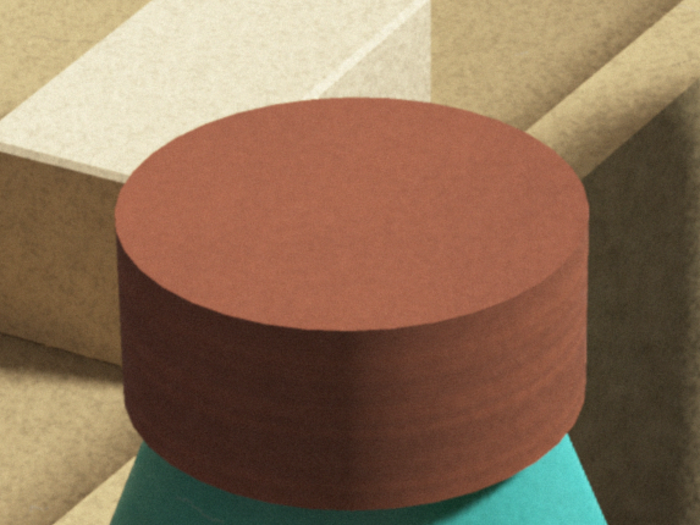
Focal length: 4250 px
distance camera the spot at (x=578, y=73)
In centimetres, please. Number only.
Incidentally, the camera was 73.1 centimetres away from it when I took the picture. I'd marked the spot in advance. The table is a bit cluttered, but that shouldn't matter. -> 73.1
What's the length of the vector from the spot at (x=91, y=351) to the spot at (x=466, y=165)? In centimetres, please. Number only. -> 31.6
